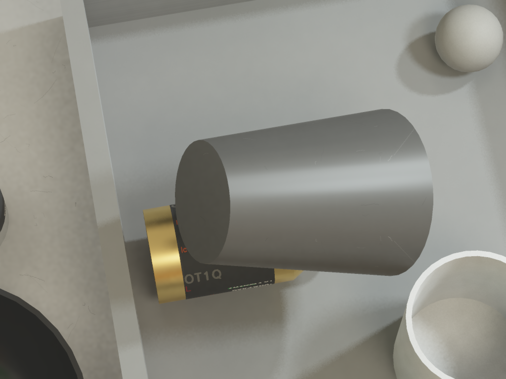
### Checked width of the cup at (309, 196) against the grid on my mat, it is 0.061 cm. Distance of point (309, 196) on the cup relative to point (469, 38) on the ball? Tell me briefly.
Estimated: 19.6 cm.

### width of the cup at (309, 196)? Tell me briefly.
0.061 cm can't be right. It looks like about 7.6 cm.

